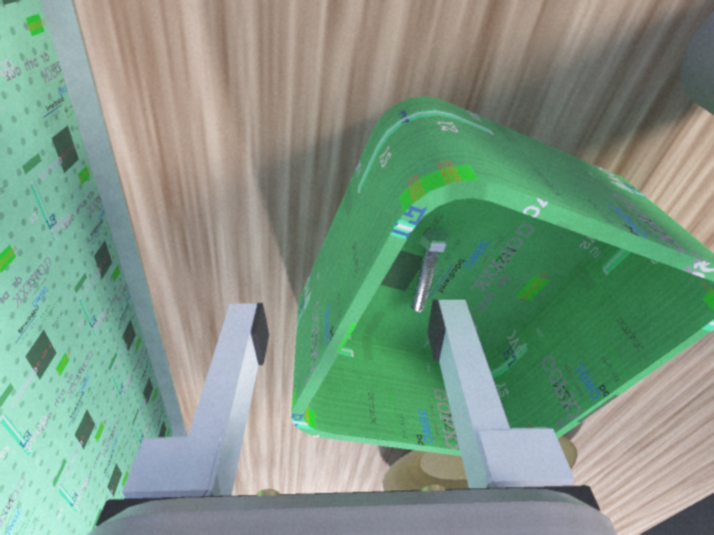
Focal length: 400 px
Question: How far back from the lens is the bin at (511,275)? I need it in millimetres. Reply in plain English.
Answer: The distance from the camera to the bin at (511,275) is 230 mm.

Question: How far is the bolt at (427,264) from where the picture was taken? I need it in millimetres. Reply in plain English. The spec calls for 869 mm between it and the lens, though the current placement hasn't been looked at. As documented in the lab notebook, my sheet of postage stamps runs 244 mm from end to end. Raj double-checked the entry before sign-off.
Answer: The range from the camera to the bolt at (427,264) is 208 mm.

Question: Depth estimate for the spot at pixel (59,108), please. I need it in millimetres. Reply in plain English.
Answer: The depth of the spot at pixel (59,108) is 690 mm.

